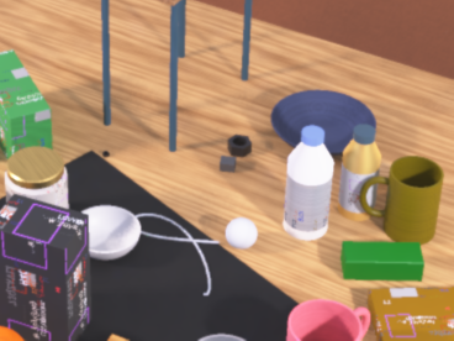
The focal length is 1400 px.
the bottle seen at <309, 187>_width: 0.06 metres.
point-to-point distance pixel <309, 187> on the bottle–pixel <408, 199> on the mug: 0.13 metres.
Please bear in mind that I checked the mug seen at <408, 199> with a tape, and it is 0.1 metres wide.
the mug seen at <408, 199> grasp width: 0.1 metres.
